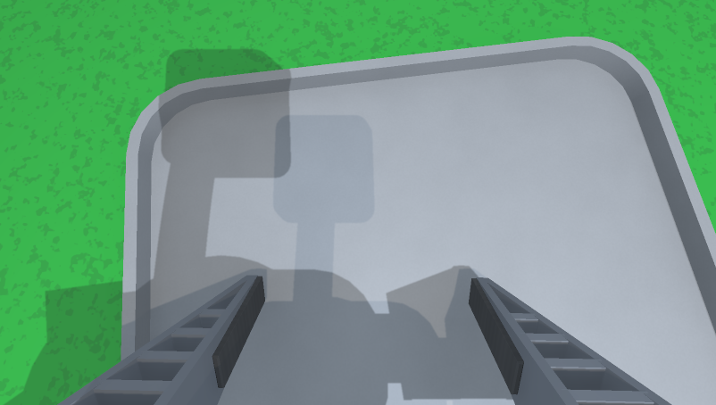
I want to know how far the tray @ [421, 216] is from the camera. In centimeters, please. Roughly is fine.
About 14cm.
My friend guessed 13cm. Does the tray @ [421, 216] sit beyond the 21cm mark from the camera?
No.
